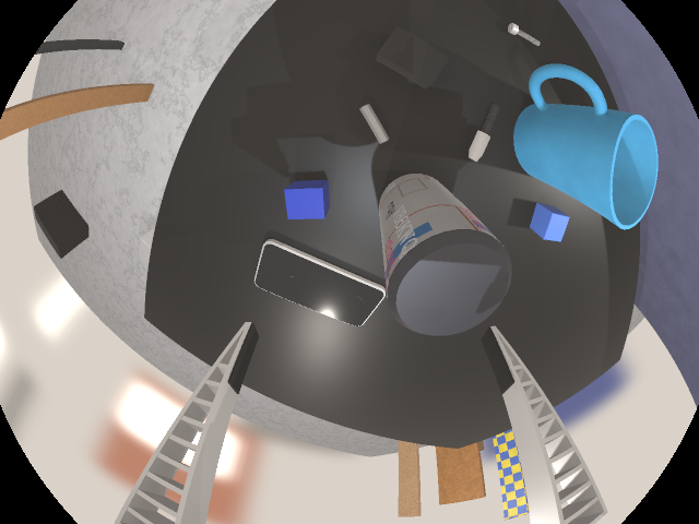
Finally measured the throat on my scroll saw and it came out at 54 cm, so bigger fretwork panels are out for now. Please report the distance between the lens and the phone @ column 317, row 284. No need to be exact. Approximately 25 cm
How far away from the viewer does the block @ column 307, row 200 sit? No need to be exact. Approximately 18 cm
